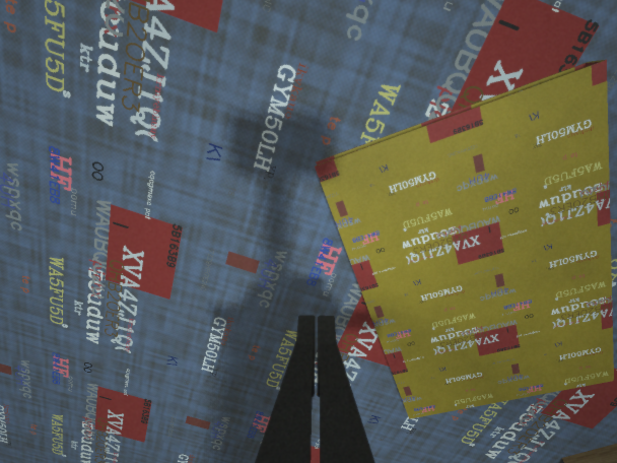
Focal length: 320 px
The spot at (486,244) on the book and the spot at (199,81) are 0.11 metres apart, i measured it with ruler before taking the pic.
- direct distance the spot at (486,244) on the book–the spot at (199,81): 0.11 metres
